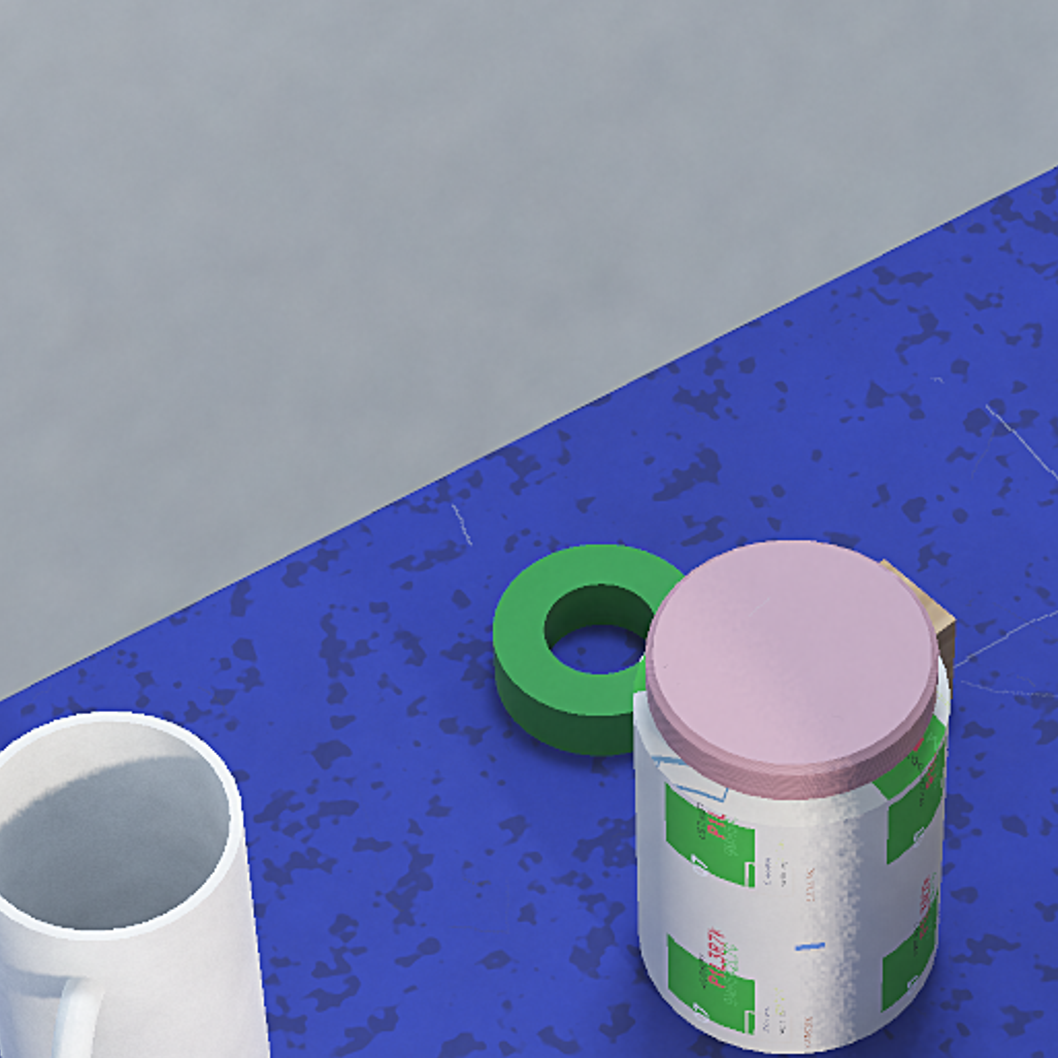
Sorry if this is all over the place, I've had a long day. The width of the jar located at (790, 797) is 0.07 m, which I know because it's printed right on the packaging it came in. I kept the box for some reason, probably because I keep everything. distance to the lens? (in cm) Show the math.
Real span: about 7.0 cm (your figure)
Edges: (636, 797), (943, 797)
Span in pixels = 943 - 636 = 307 px
Focal length: about 5880 px
Depth = focal length * real span / span in pixels = 5880 * 7.0 / 307 = 134.1 cm
